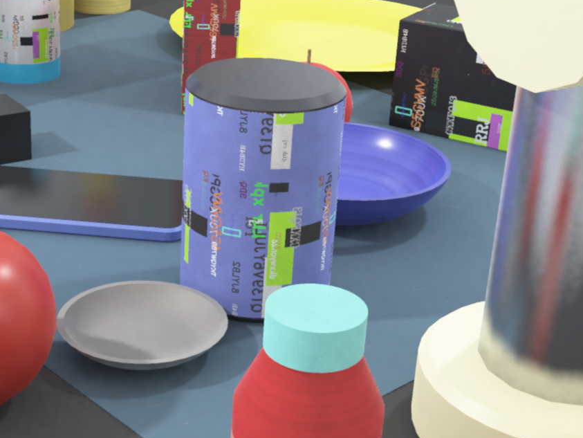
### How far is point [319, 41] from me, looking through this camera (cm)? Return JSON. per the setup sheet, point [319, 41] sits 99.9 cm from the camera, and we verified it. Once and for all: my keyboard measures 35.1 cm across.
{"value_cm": 99.9}

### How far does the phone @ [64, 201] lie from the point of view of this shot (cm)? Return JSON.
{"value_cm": 63}

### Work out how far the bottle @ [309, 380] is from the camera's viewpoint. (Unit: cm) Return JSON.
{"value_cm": 32.4}

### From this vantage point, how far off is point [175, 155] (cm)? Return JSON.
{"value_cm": 73}

